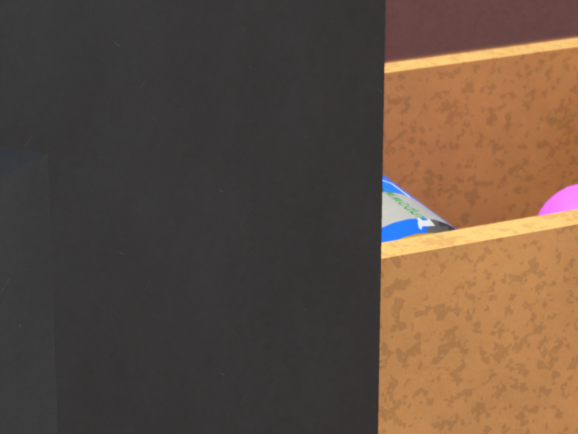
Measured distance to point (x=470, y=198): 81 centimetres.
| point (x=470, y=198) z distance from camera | 81 centimetres |
